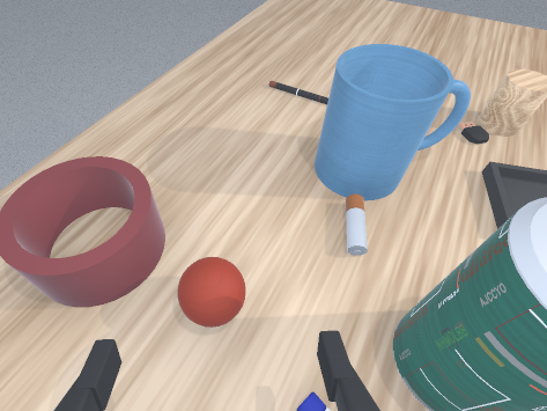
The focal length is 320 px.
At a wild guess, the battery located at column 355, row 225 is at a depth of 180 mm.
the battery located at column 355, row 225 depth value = 250 mm
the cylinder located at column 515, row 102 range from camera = 324 mm
